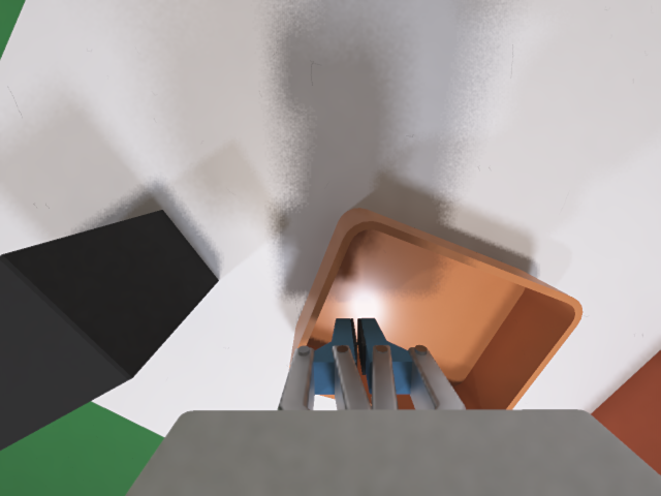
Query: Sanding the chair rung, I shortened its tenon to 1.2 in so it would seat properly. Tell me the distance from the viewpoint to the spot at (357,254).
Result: The camera is separated from the spot at (357,254) by 6 in.
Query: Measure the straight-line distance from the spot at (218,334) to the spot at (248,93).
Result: The distance from the spot at (218,334) to the spot at (248,93) is 5.7 in.
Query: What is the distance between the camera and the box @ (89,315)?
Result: The scene depth at the box @ (89,315) is 3.3 in.
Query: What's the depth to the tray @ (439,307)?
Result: The tray @ (439,307) is at a depth of 6.5 in.
